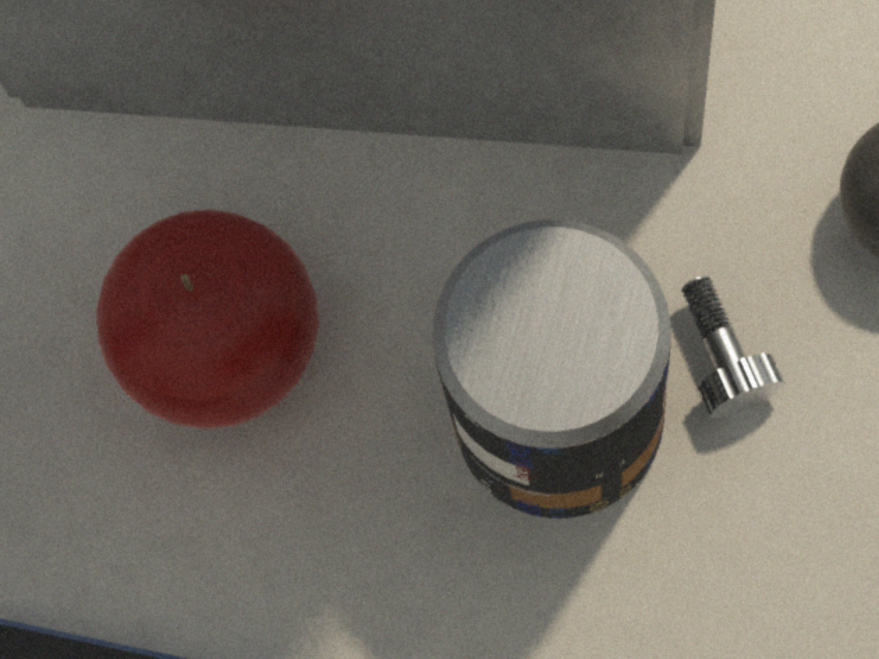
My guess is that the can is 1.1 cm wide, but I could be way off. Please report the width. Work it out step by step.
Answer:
Depth ≈ 67.8 cm
Edge pixels: (438, 369), (667, 369)
Size in the image = 667 − 438 = 229 px
Focal length ≈ 2200 px
Actual size = depth × size in the image / focal length = 67.8 × 229 / 2200 = 7.1 cm
